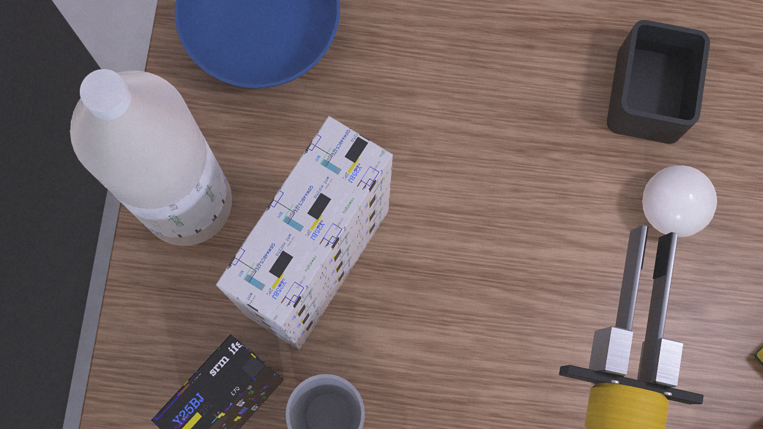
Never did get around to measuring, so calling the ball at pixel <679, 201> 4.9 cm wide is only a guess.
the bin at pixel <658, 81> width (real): 8.5 cm
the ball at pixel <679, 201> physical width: 6.5 cm
